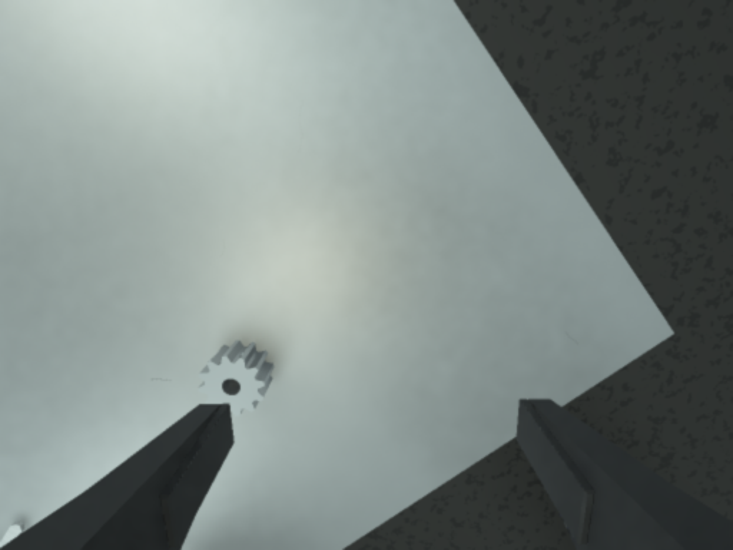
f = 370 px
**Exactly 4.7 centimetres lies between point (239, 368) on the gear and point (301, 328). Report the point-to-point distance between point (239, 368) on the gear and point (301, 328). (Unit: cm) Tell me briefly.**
It comes to 4.7 centimetres.

